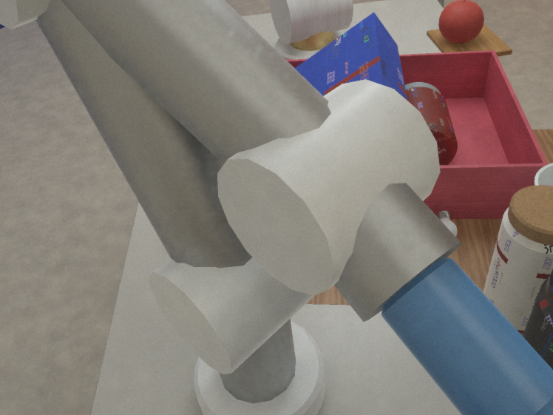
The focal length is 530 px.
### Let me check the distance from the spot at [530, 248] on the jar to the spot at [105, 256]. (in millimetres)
Around 1598 mm.

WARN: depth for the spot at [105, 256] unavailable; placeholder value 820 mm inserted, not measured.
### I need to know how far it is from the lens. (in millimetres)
Around 1799 mm.

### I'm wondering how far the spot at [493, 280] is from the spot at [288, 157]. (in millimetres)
Around 305 mm.

